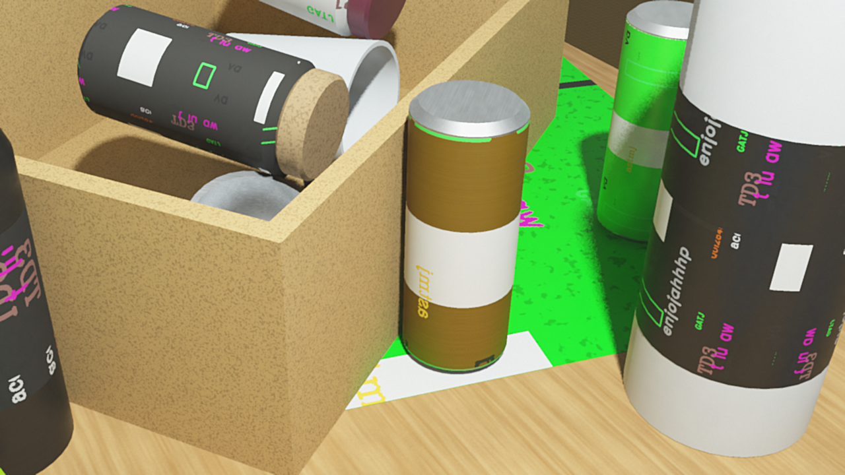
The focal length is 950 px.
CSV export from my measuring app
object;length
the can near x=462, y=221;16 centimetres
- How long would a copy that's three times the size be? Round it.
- 48 centimetres
